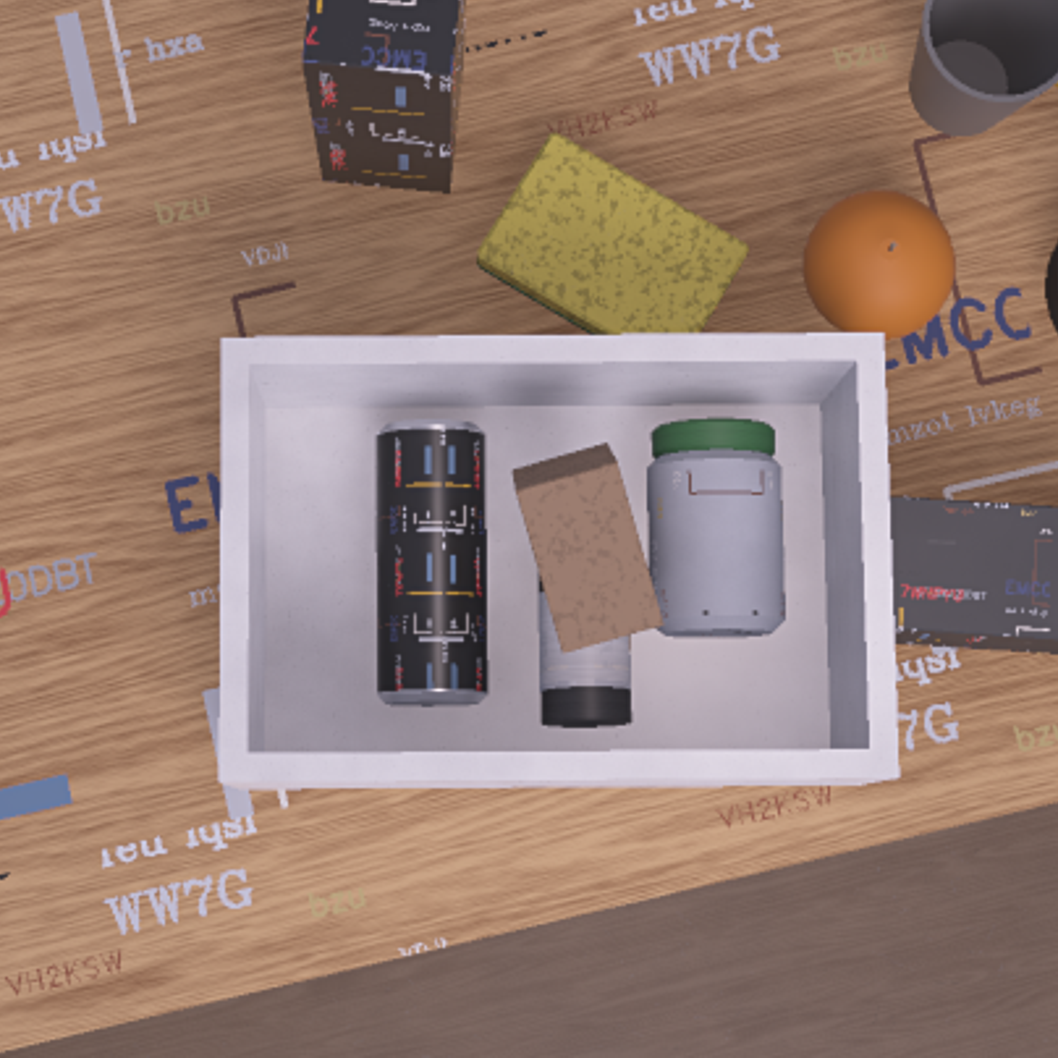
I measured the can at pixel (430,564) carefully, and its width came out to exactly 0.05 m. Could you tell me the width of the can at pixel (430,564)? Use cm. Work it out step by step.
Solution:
Real span ≈ 5.0 cm, as given
So the width is 5.0 cm.
